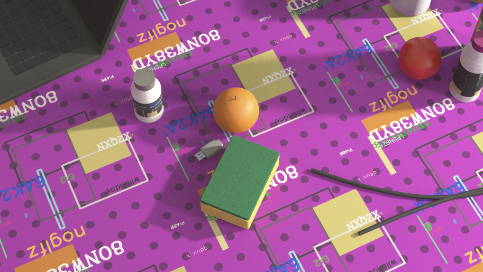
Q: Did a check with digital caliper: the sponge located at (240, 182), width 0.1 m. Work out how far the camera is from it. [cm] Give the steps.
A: True size ≈ 10.0 cm (as stated)
Endpoints: (214, 169), (265, 193)
Size in pixels = √((265 - 214)² + (193 - 169)²) = 56 px
Focal length ≈ 930 px
Depth = focal length × true size / size in pixels = 930 × 10.0 / 56 = 166.1 cm
